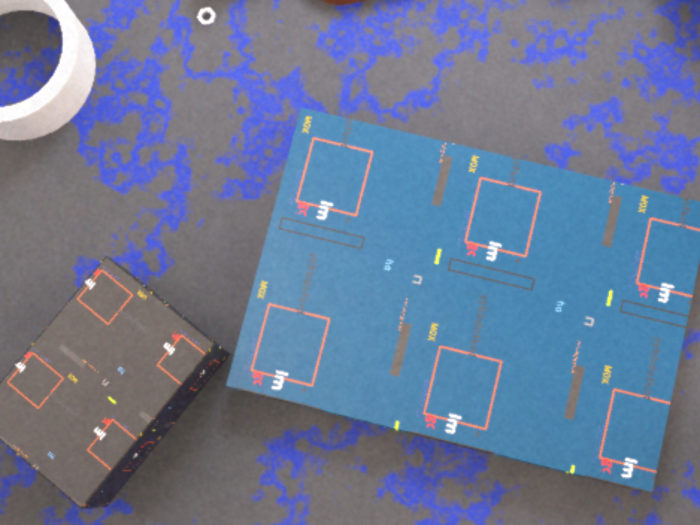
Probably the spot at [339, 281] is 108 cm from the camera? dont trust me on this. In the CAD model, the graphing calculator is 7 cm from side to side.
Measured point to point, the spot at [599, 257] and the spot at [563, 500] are 14 cm apart.
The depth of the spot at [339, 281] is 84 cm.
